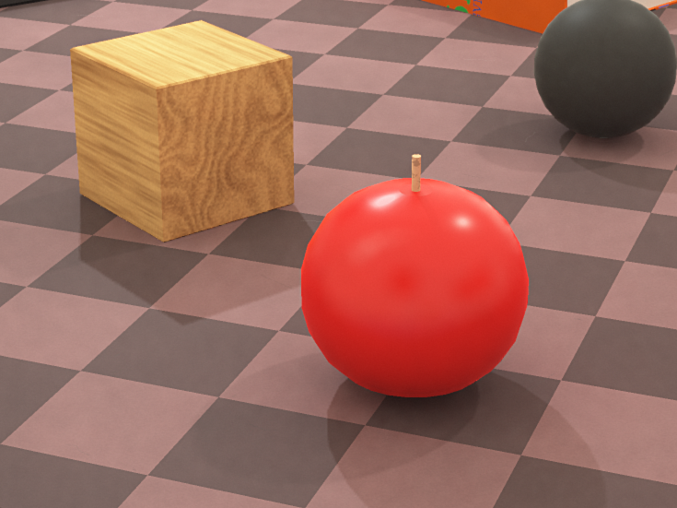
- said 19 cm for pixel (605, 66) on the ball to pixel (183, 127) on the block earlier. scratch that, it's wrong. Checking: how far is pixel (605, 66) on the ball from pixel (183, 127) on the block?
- 17.3 cm.
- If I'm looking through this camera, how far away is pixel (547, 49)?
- 65.3 cm.
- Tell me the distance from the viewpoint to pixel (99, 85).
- 58.5 cm.
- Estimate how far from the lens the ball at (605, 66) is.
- 63.8 cm.
